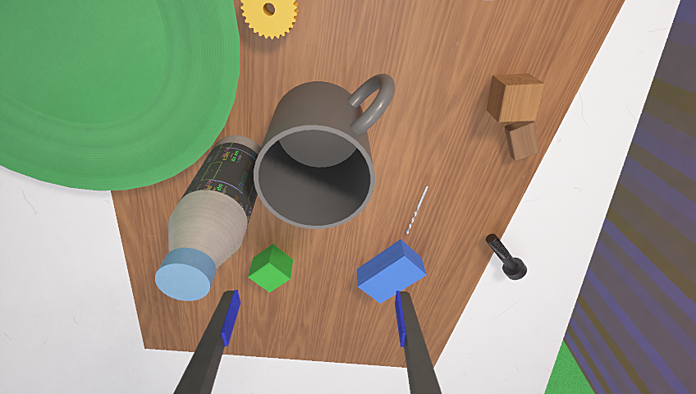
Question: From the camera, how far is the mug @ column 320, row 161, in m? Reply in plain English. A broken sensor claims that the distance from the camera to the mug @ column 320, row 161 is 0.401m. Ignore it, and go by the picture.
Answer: It's roughly 0.329m from the lens.

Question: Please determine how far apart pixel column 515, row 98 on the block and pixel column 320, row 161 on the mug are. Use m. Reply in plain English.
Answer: Close to 0.165m.

